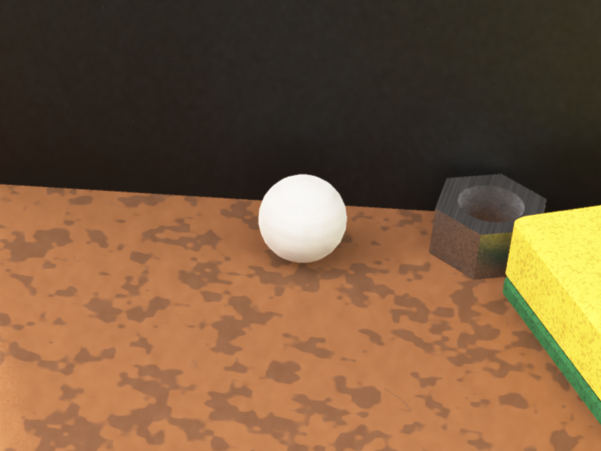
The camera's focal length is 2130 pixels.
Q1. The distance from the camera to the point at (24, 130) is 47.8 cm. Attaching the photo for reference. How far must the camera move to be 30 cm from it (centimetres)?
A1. 17.8

